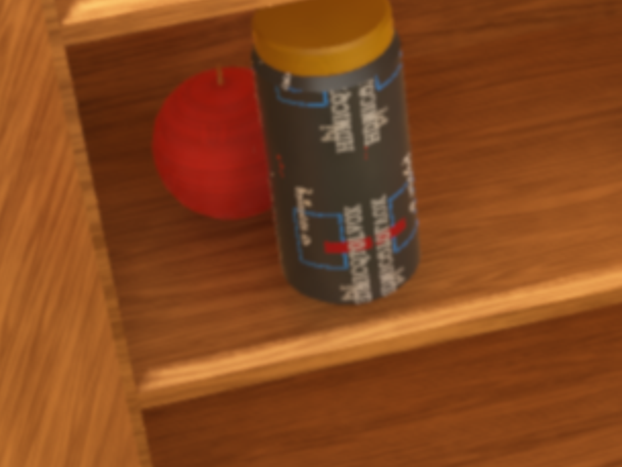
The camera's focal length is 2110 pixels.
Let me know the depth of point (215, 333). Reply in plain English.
Roughly 101.6 centimetres.

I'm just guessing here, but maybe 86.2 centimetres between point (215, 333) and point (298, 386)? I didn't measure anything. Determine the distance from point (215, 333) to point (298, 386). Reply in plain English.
It's about 27.4 centimetres.

